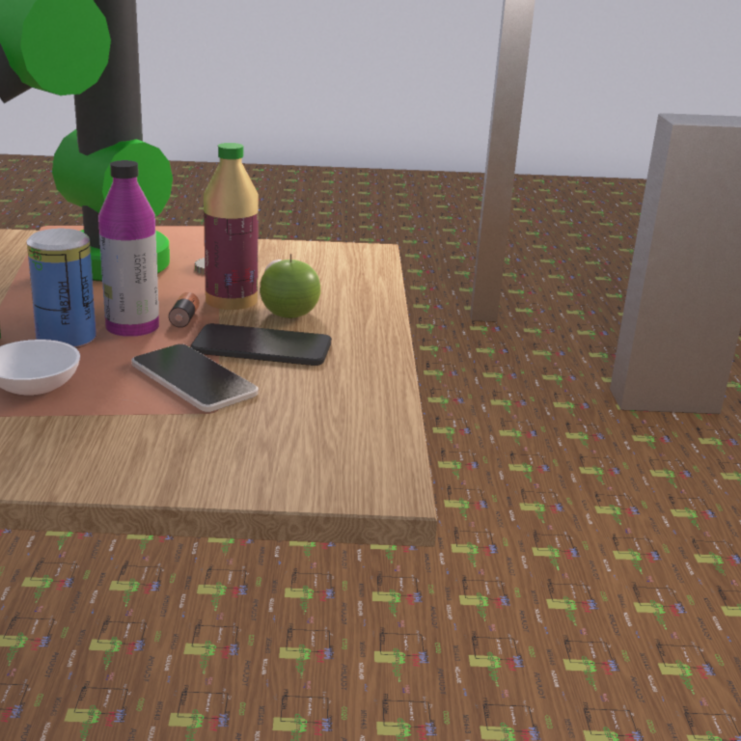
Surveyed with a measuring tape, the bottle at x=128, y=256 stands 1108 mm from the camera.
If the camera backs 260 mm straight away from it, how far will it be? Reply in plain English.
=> That comes to 1368 mm.
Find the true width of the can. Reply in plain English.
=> 64 mm
